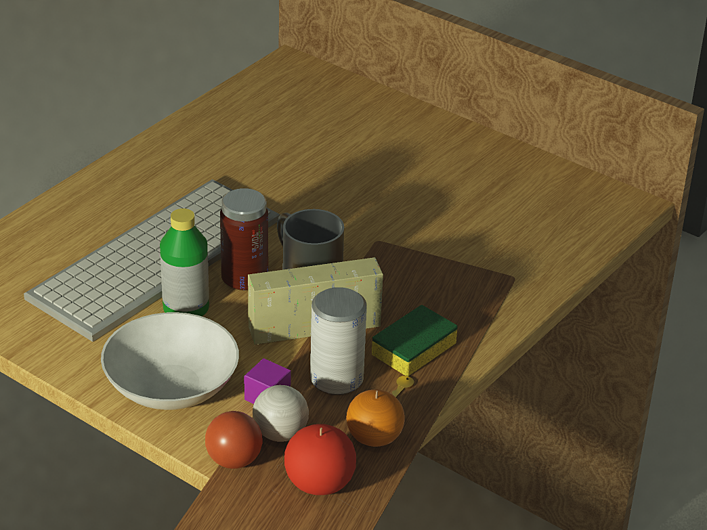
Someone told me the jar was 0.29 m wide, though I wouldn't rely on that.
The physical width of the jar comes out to 0.06 m.
